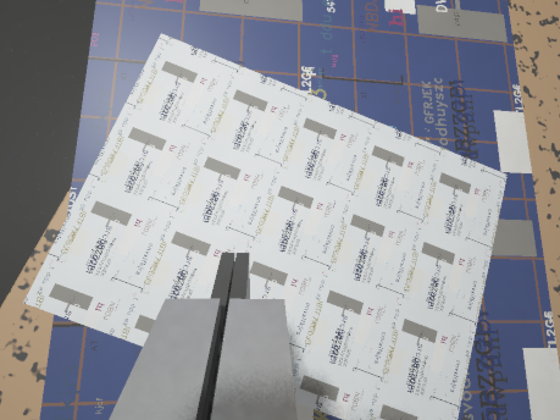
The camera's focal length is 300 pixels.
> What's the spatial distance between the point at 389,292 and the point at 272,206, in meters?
My estimate is 0.104 m.
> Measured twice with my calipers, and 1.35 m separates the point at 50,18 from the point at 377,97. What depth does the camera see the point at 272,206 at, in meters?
0.221 m from the camera.
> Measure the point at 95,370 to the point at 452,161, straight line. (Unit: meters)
0.294 m
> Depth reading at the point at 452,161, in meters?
That's 0.252 m.
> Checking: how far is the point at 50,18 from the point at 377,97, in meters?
The stated value is 1.35 m.
